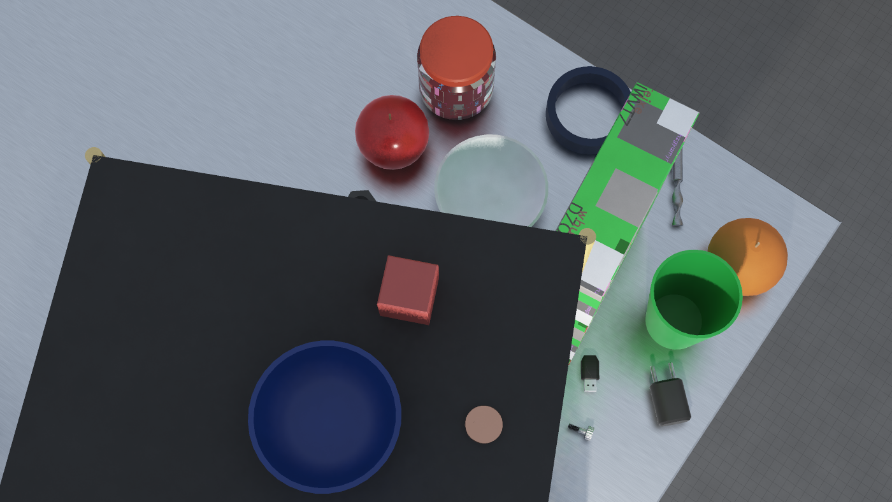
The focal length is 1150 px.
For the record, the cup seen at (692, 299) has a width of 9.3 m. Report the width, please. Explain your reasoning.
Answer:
9.3 m can't be right, so I'll go by the picture.
Distance from the camera: about 109.7 cm
Endpoints: (646, 315), (737, 276)
Size in pixels = sqrt((737 - 646)^2 + (315 - 276)^2) = 99 px
Physical size = distance from the camera * size in pixels / focal length = 109.7 * 99 / 1150 = 9.4 cm
